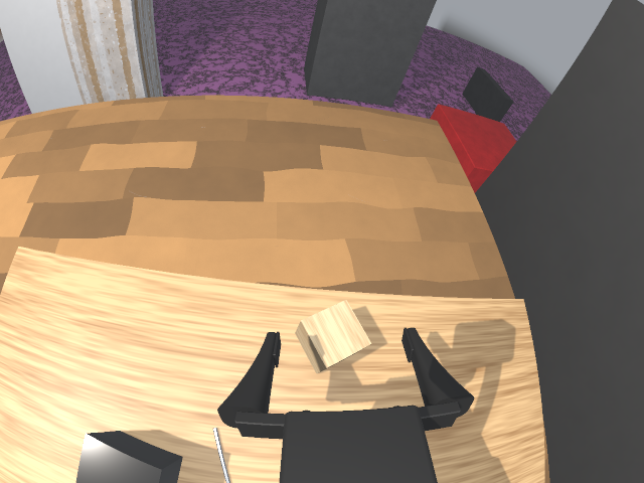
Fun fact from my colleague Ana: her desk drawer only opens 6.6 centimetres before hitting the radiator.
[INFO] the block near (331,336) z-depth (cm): 20
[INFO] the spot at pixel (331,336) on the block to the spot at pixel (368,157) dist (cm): 24
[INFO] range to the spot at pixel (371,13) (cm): 127
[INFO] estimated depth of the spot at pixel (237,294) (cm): 24
